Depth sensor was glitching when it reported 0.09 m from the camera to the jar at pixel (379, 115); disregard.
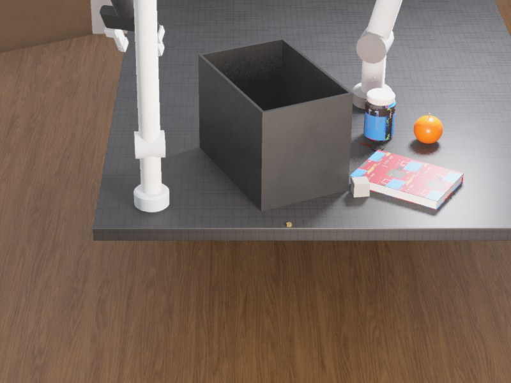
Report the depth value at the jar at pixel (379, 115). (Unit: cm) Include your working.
True size ≈ 11.5 cm
Opposite edges: (377, 141), (381, 88)
Size in pixels = sqrt((381 - 377)^2 + (141 - 88)^2) = 53 px
Focal length ≈ 1320 px
Depth = focal length * true size / size in pixels = 1320 * 11.5 / 53 = 286.4 cm
